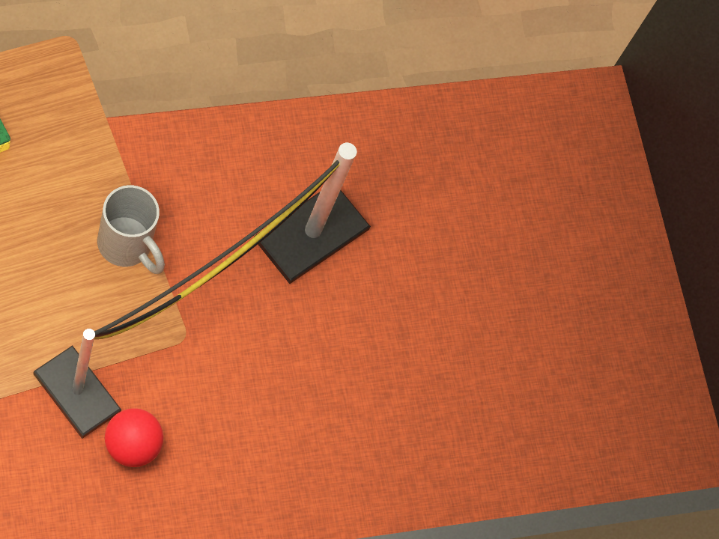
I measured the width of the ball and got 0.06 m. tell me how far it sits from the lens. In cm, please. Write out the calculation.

Real size ≈ 6.0 cm (as stated)
Endpoints: (105, 437), (162, 437)
Size in pixels = 162 - 105 = 57 px
Focal length ≈ 2110 px
Depth = focal length · real size / size in pixels = 2110 · 6.0 / 57 = 222.1 cm
